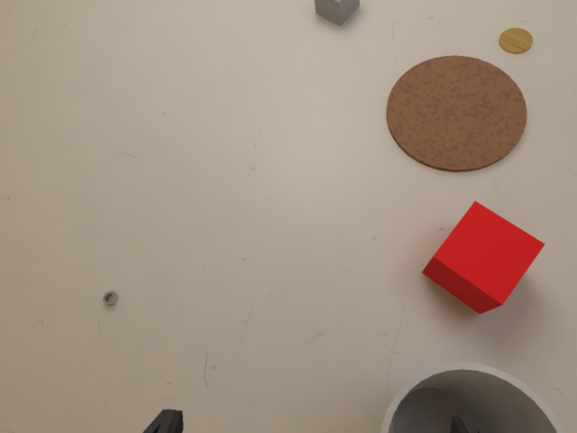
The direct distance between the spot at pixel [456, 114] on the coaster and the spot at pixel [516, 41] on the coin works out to 8.6cm.
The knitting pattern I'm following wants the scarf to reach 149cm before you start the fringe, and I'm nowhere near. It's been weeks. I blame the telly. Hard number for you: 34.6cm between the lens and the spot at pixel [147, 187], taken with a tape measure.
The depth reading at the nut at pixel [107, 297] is 31.5cm.
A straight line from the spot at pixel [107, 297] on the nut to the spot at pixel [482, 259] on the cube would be 26.5cm long.
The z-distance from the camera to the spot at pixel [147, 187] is 34.6cm.
